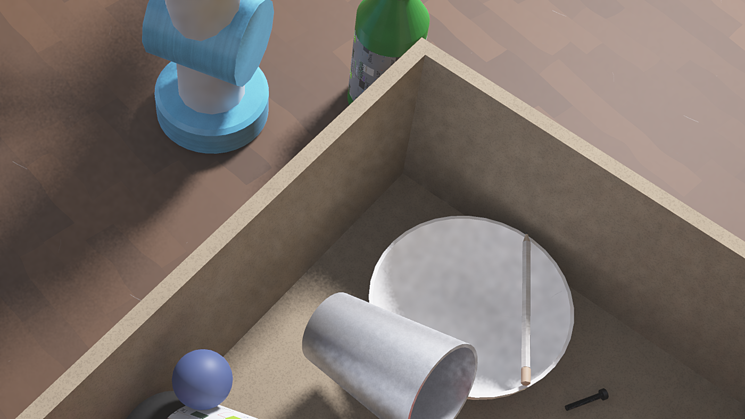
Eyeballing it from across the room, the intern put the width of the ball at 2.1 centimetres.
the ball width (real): 4.2 centimetres
